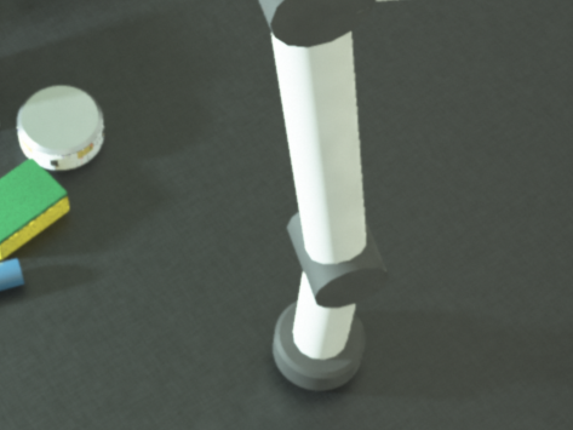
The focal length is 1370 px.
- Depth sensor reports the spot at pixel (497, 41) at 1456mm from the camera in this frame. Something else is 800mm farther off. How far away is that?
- 2256mm
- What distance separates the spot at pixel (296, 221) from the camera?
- 1094mm
